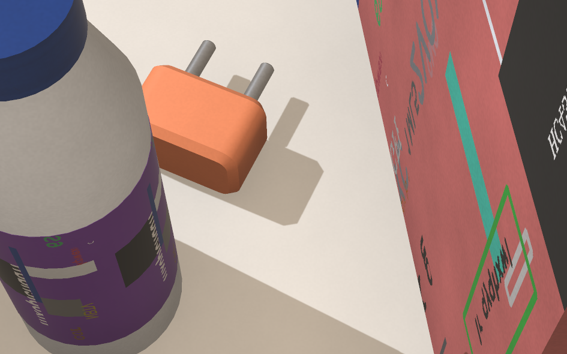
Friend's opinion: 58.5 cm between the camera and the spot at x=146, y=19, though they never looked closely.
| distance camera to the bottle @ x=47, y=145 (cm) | 22.2 |
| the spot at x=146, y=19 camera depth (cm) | 36.6 |
